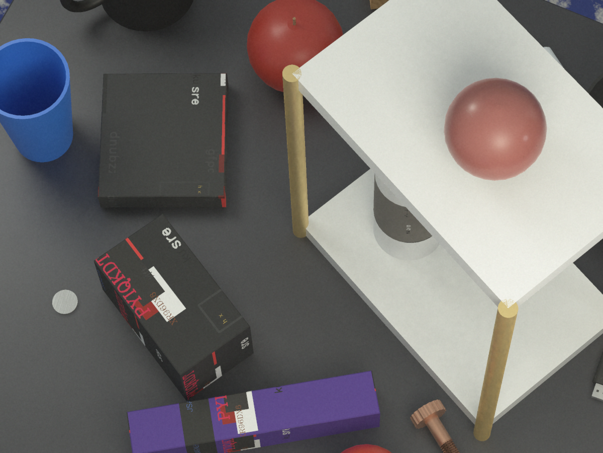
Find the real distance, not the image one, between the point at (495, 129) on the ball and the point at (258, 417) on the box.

roughly 0.38 m

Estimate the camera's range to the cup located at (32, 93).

Estimated at 1.78 m.

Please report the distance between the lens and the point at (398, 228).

I'd say 1.67 m.

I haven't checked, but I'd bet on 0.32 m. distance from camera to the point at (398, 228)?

The camera is 1.67 m from the point at (398, 228).

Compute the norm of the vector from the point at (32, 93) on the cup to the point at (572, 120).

About 0.53 m.

